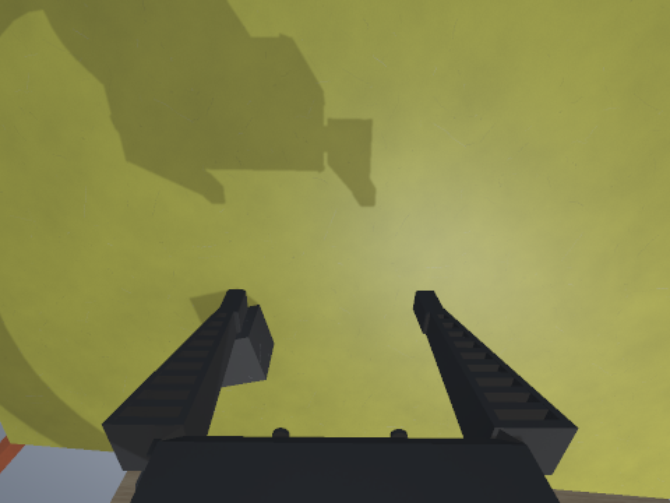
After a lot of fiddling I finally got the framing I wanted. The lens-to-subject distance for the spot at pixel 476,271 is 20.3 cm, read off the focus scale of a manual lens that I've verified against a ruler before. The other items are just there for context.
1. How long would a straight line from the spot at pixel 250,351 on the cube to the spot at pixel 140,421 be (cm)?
about 11.1 cm
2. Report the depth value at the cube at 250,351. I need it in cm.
about 18.4 cm
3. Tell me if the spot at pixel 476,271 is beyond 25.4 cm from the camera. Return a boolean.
false
